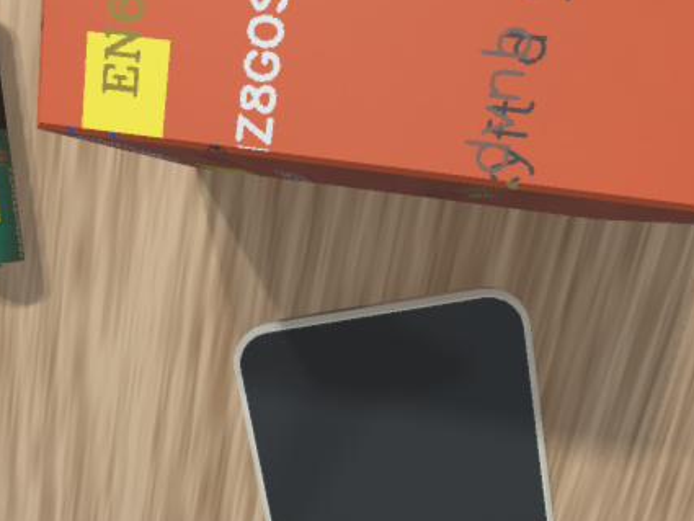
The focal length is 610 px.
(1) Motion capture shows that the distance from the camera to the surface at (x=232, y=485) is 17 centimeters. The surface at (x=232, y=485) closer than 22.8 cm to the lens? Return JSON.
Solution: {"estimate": true}
